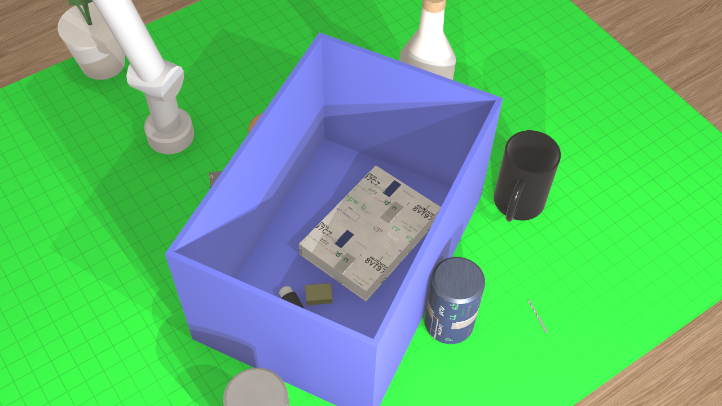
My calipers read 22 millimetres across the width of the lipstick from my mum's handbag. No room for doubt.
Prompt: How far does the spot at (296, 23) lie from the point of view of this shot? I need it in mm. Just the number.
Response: 1508

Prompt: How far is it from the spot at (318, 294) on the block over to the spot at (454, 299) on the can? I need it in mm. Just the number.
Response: 207

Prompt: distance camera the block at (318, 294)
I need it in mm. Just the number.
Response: 1204

